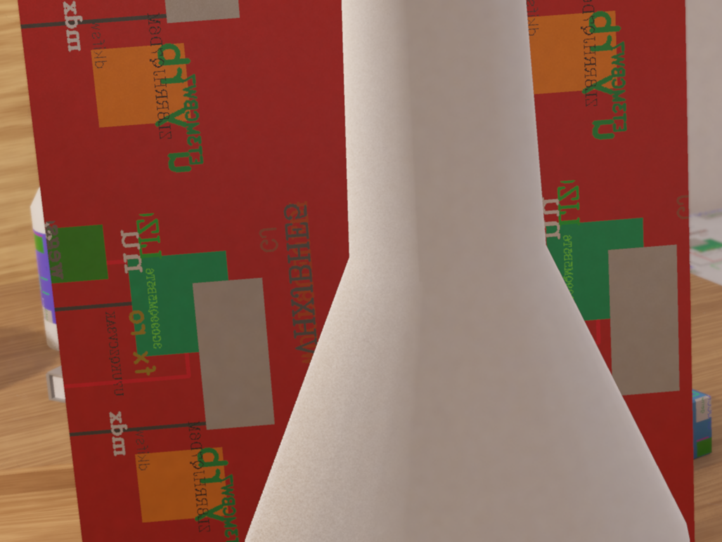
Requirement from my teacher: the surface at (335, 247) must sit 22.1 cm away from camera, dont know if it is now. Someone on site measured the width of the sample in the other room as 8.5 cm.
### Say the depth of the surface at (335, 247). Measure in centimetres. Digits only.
60.1

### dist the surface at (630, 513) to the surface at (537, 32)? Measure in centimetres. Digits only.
30.2

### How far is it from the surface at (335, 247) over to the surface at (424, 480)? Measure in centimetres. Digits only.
31

